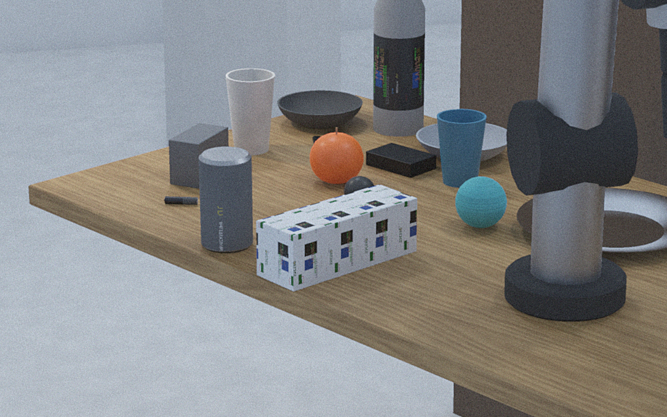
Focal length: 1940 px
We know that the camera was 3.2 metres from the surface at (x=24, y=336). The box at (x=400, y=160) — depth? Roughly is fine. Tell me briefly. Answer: Depth: 2.3 metres.
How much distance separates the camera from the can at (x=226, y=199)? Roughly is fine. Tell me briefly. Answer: The camera is 2 metres from the can at (x=226, y=199).
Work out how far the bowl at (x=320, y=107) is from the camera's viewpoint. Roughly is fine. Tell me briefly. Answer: The camera is 2.5 metres from the bowl at (x=320, y=107).
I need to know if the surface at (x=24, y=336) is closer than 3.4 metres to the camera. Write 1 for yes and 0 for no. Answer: 1
